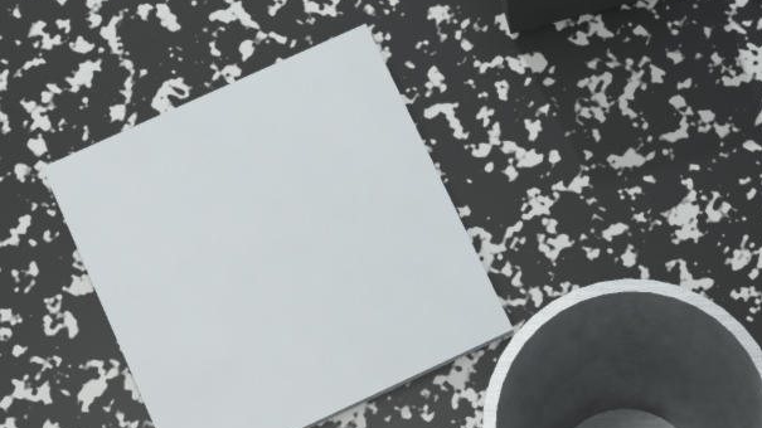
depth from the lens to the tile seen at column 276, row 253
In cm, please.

57.3 centimetres

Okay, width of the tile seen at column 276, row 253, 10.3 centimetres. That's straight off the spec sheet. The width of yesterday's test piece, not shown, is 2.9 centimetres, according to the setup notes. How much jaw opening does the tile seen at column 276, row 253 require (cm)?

10.3 centimetres

